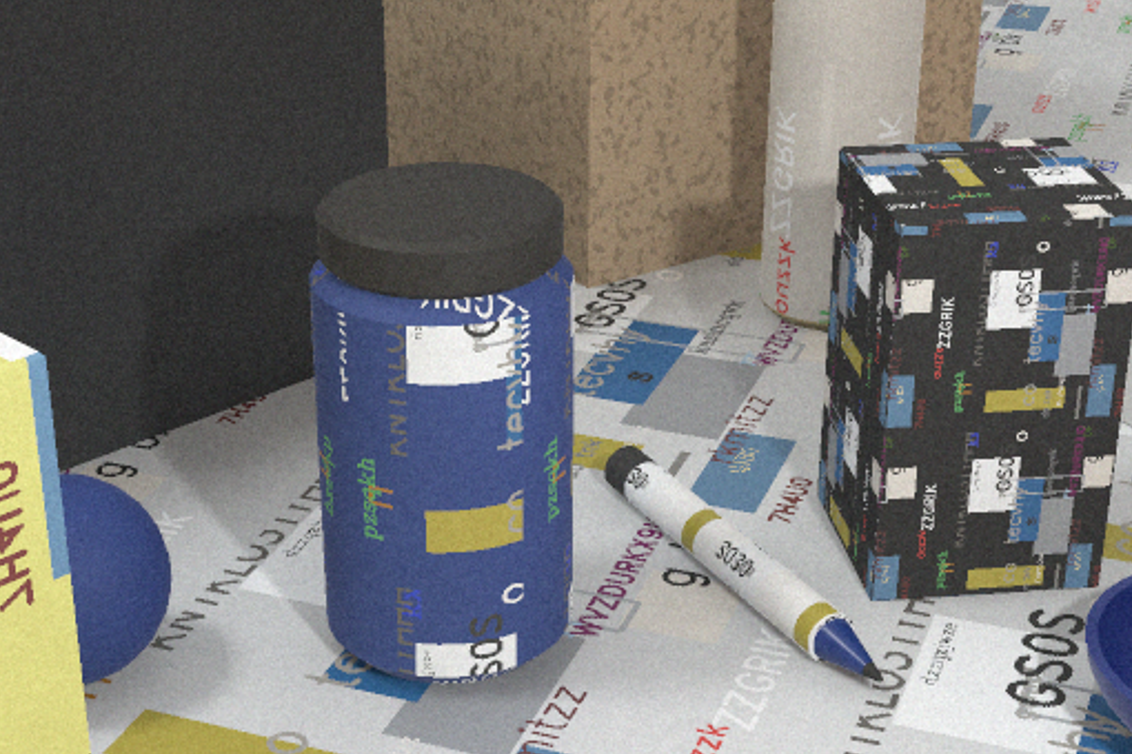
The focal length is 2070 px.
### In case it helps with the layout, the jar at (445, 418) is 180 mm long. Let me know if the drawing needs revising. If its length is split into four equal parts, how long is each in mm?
45 mm

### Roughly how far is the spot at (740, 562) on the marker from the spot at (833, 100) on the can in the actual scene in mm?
271 mm

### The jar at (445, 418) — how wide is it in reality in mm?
86 mm

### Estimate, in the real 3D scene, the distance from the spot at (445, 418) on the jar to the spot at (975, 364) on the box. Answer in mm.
198 mm

